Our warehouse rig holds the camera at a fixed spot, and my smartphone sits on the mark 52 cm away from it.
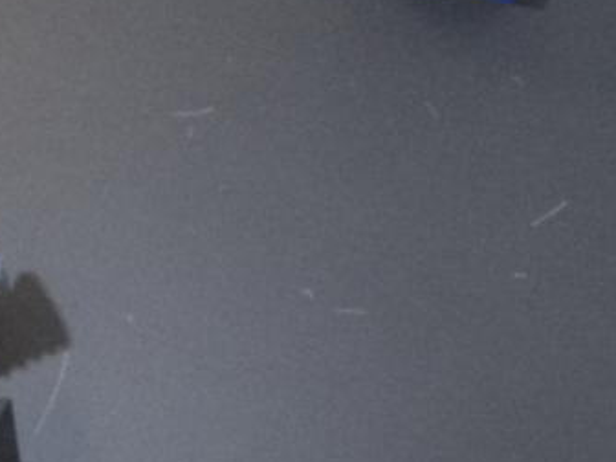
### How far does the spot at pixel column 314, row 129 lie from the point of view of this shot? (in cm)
19.4 cm.

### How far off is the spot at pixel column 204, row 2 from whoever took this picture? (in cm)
20.9 cm.

